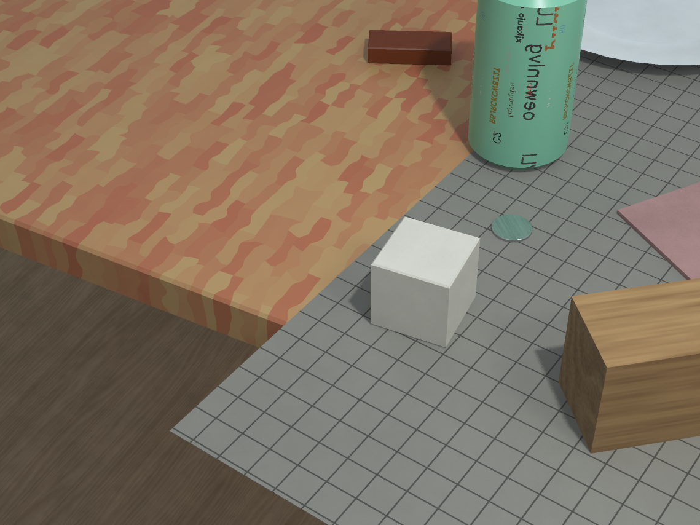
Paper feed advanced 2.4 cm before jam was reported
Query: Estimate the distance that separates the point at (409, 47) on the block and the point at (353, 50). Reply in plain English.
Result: Straight line: 4.7 cm.
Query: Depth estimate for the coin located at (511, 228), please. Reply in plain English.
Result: That's 71.4 cm.
